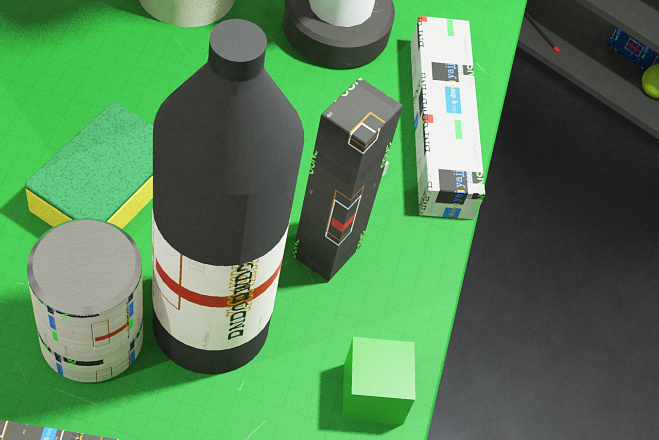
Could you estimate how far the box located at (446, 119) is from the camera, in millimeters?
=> 914
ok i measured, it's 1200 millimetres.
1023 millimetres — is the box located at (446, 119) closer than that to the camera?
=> No.
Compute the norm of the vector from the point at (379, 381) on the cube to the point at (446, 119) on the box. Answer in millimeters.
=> 336
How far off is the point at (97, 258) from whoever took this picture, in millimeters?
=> 936
